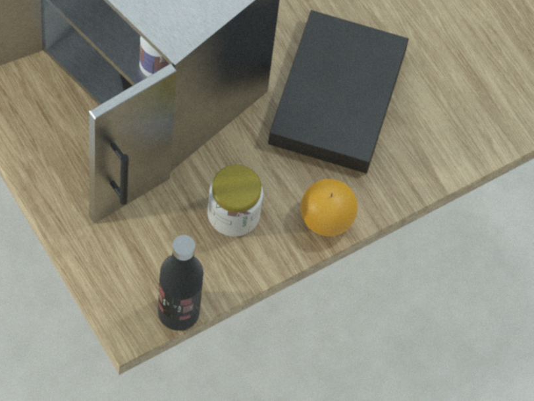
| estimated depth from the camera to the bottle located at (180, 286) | 3.7m |
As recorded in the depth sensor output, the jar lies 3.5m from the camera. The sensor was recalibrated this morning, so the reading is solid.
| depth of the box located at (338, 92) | 3.6m |
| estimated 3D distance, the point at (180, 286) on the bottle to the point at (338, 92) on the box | 0.4m |
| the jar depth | 3.5m |
